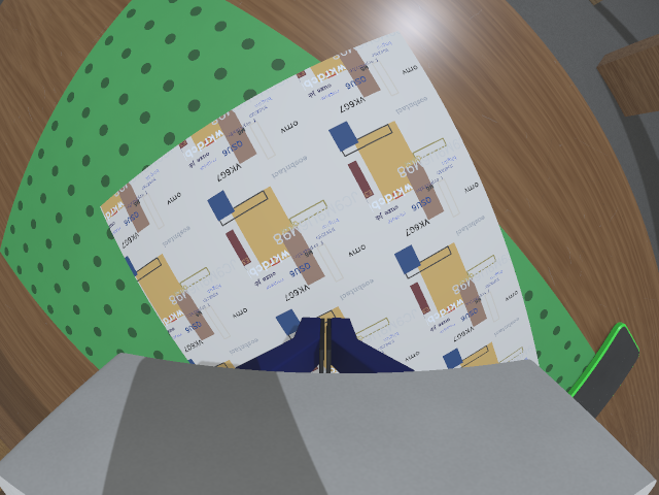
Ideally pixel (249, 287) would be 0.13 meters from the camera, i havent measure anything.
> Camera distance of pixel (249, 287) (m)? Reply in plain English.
That's 0.17 meters.
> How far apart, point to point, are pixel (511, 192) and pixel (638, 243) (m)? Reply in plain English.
The distance is about 0.162 meters.
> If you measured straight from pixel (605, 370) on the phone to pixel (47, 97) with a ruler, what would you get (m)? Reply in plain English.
0.506 meters or so.
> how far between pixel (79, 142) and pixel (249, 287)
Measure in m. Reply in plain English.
It's about 0.151 meters.
